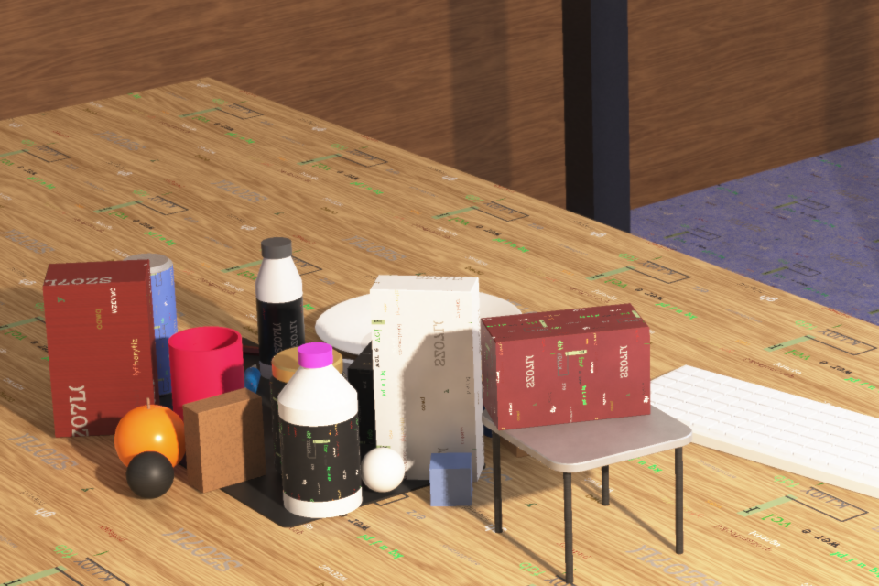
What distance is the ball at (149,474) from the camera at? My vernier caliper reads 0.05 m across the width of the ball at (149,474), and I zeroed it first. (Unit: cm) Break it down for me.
Actual size = 5.0 cm (from the question)
Edges: (126, 474), (173, 474)
Size in the image = 173 − 126 = 47 px
Focal length ≈ 2850 px
Depth = focal length × actual size / size in the image = 2850 × 5.0 / 47 = 303.2 cm
